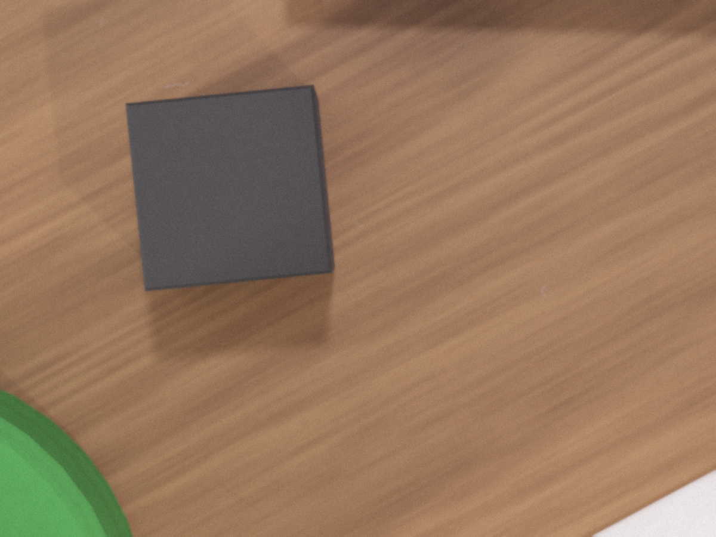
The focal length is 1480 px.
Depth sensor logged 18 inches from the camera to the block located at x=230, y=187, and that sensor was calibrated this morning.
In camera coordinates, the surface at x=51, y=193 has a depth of 20 inches.
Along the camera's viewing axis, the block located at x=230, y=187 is 18 inches out.
